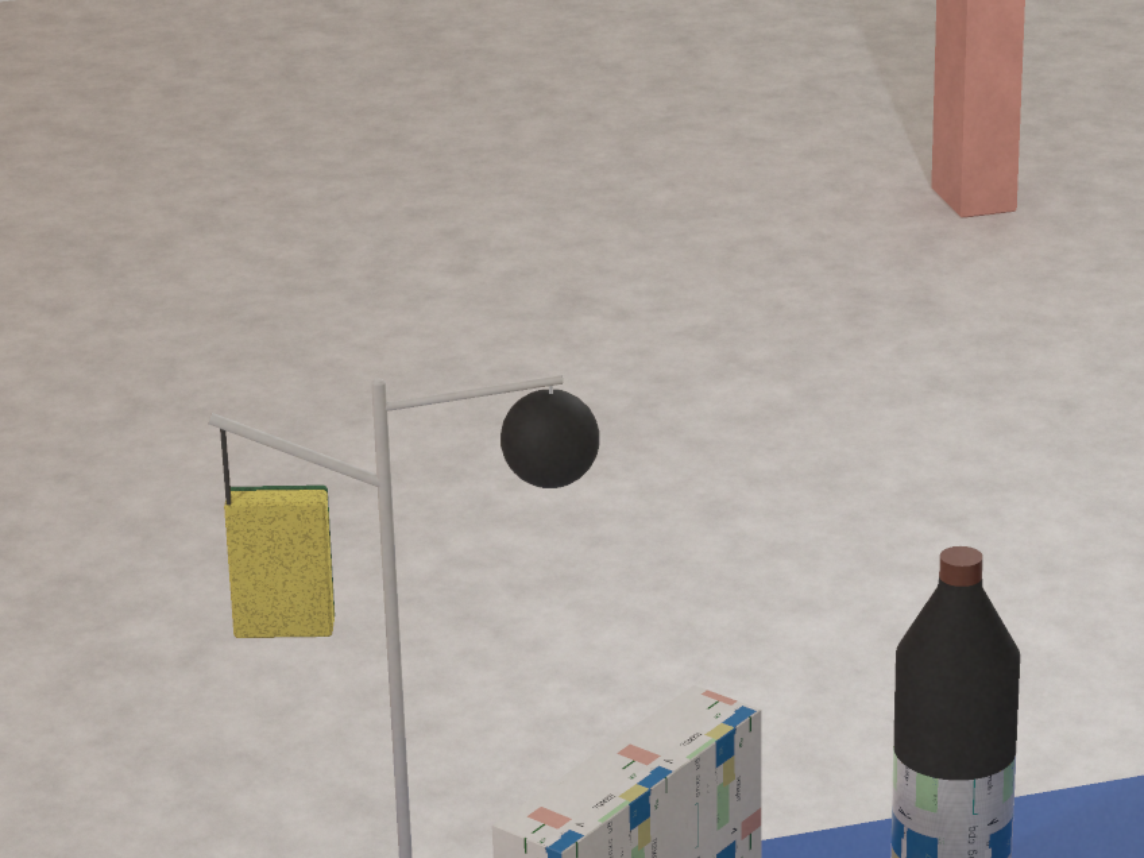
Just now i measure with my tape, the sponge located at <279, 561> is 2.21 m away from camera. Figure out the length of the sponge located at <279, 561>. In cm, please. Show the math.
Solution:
Distance = 221.0 cm (from the question)
Opposite edges: (275, 485), (284, 637)
Size in the image = √((284 − 275)² + (637 − 485)²) = 152 px
Focal length ≈ 3230 px
Actual size = distance × size in the image / focal length = 221.0 × 152 / 3230 = 10.4 cm
